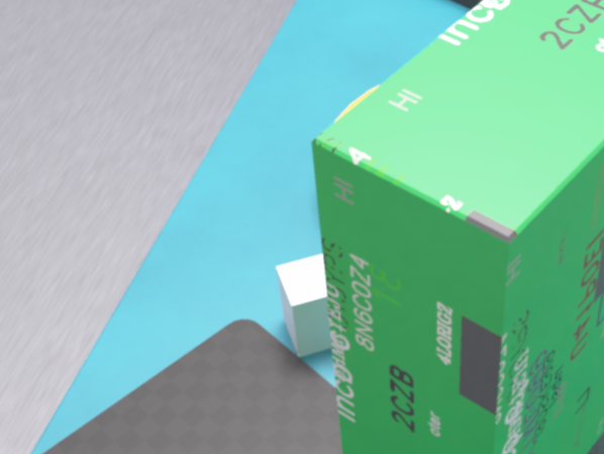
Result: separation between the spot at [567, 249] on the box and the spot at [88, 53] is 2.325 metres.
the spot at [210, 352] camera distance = 0.681 metres
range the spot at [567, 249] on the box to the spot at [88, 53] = 2.325 metres
